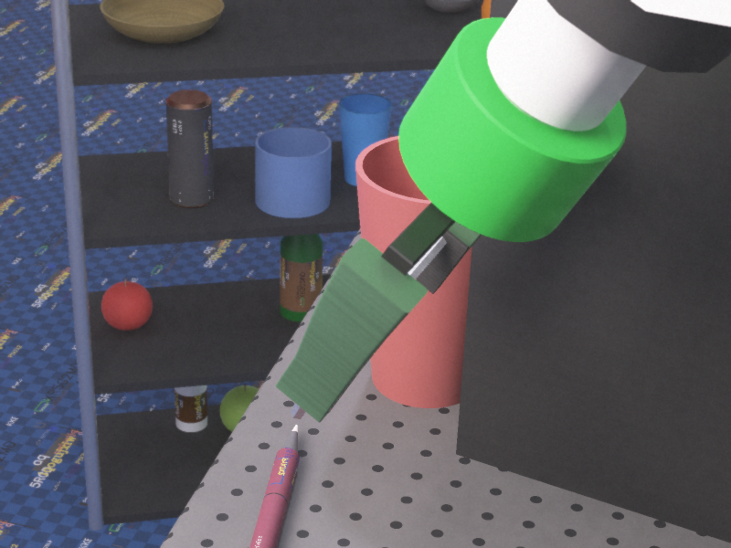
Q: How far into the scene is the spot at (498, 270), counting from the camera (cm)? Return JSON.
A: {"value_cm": 61.5}
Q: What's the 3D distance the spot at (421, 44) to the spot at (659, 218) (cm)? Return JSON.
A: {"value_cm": 116.9}
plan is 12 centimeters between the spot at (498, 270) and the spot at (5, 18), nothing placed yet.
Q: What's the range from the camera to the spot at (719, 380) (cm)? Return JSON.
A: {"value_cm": 58.9}
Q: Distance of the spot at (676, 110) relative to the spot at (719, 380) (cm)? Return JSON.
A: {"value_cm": 11.3}
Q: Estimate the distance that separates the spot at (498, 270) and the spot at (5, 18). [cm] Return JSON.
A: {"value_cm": 309.7}
